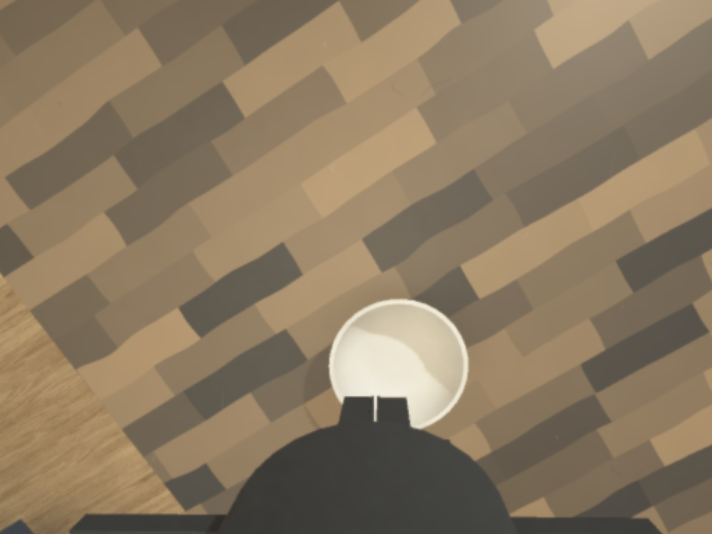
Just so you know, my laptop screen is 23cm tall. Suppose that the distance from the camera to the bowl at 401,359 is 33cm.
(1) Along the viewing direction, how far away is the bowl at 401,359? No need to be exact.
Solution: 33cm
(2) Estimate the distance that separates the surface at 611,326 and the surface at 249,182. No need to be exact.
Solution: 34cm
